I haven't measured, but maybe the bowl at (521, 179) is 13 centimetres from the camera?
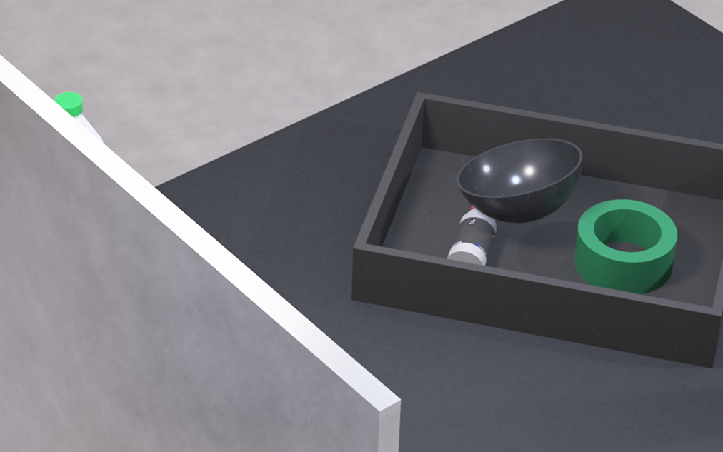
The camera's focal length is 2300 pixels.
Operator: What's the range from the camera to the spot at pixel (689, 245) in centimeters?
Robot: about 263 centimetres
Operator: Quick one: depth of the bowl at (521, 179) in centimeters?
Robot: about 264 centimetres
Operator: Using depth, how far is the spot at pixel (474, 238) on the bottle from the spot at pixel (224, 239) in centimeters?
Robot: about 29 centimetres
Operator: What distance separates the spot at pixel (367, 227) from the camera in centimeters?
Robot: about 252 centimetres
